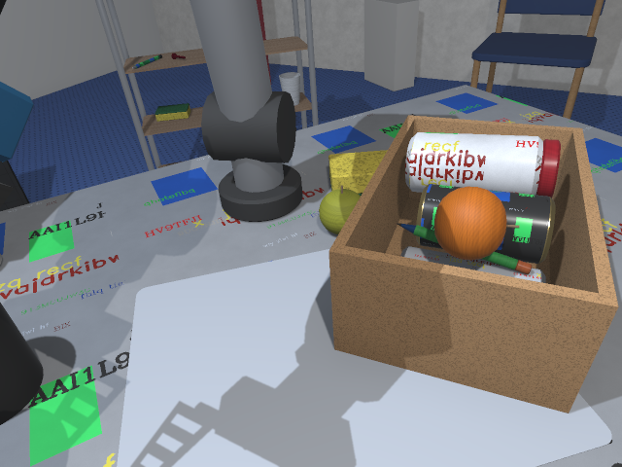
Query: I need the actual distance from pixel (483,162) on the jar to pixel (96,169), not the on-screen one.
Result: From pixel (483,162) on the jar to pixel (96,169) it is 220.7 cm.
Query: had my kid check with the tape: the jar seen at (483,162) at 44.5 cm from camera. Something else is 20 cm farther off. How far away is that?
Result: Going by the figure you gave, it's 64.5 cm.
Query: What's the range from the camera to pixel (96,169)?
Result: Pixel (96,169) has a depth from the camera of 223.9 cm.
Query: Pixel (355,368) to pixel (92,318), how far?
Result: The Euclidean distance from pixel (355,368) to pixel (92,318) measures 29.1 cm.
